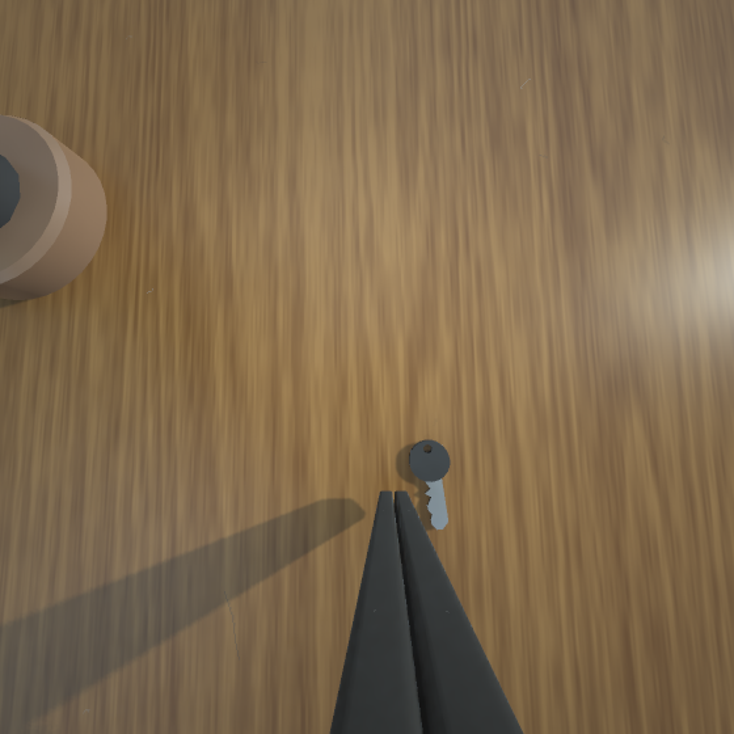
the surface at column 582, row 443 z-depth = 5 inches
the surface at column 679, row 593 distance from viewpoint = 4.7 inches
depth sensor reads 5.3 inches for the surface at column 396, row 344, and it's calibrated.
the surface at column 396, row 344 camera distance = 5.3 inches
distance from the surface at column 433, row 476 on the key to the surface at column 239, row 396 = 4 inches
